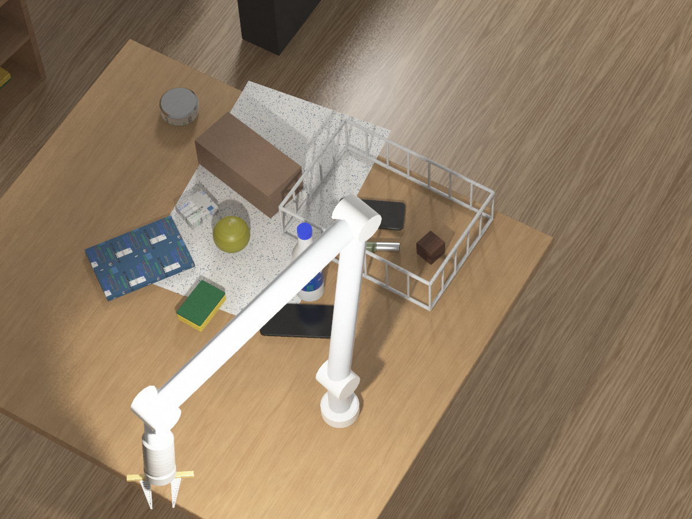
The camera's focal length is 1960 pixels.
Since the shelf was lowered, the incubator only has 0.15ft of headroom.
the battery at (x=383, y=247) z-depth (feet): 13.3
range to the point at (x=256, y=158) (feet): 13.5
